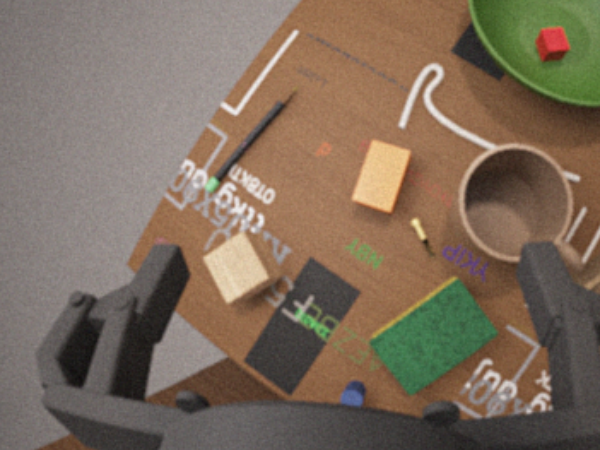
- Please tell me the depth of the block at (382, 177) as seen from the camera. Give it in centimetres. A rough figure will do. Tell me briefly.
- 33 cm or so.
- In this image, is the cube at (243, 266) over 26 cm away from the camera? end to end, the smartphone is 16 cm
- yes
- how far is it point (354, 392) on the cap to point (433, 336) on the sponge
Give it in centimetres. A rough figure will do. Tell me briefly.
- They're about 8 cm apart.
